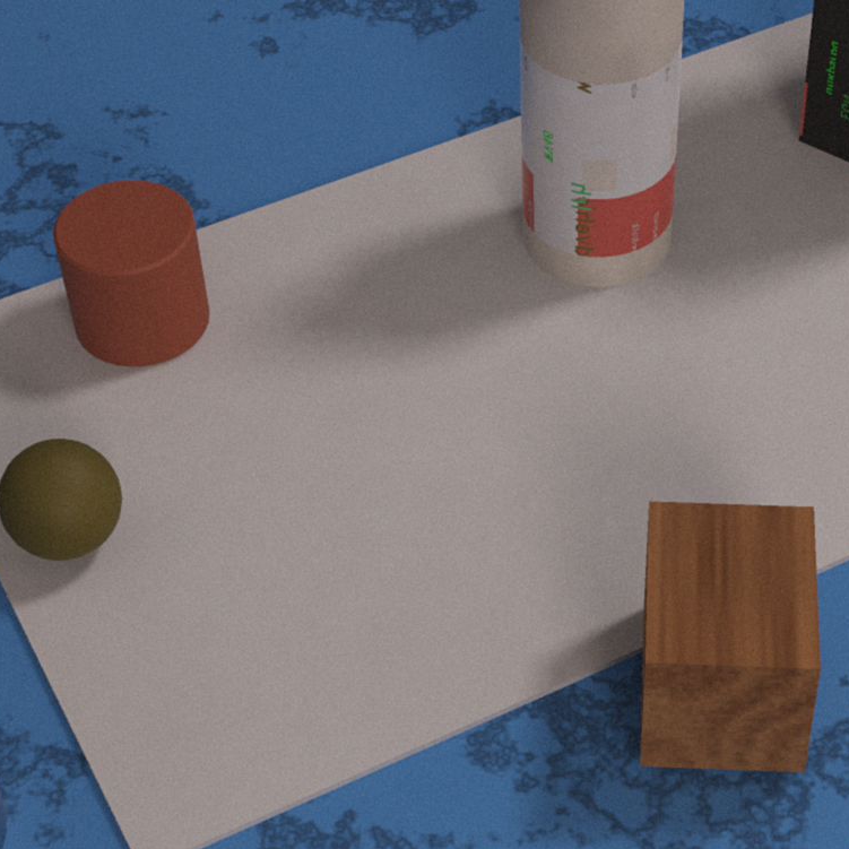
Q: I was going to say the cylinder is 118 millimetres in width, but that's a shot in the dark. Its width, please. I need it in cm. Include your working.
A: Distance from the camera ≈ 76.4 cm
Edge pixels: (66, 289), (200, 257)
Apparent size = √((200 − 66)² + (289 − 257)²) = 138 px
Focal length ≈ 2200 px
True size = distance from the camera × apparent size ÷ focal length = 76.4 × 138 ÷ 2200 = 4.8 cm
